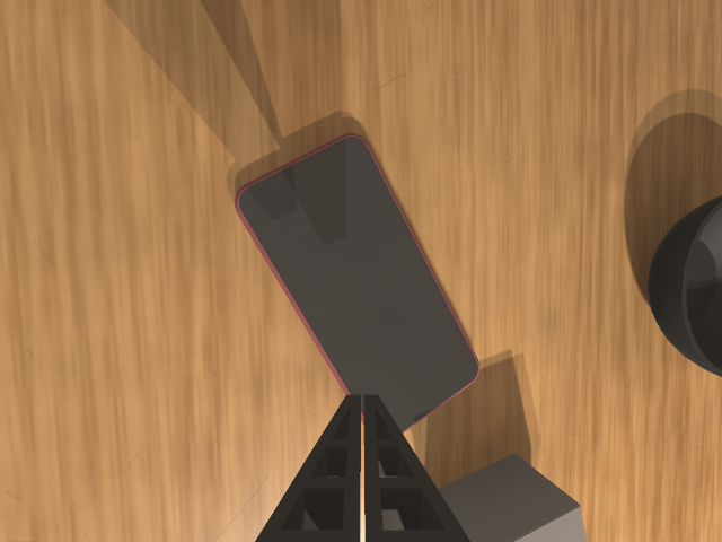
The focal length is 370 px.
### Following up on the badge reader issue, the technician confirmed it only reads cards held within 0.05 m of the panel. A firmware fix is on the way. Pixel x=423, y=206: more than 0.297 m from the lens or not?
No

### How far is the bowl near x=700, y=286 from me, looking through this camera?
0.242 m

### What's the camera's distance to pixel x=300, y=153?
0.174 m

